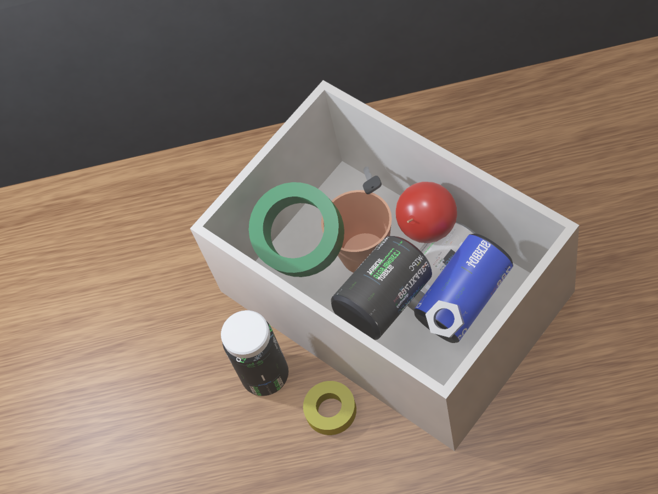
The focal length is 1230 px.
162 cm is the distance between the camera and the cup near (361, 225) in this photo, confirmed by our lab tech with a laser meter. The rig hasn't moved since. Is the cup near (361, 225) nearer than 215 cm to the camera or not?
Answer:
yes
